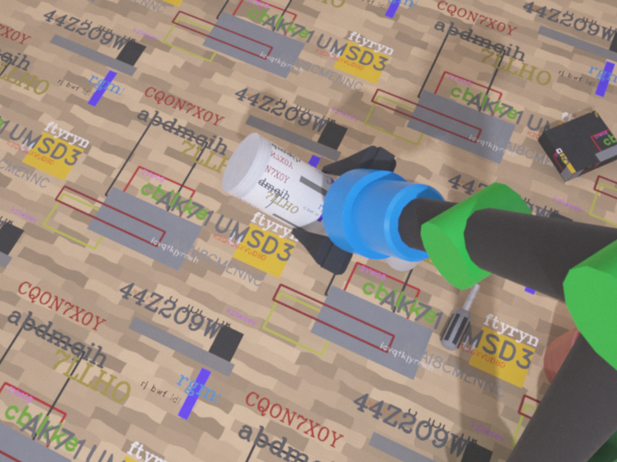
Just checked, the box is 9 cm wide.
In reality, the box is 9 cm wide.
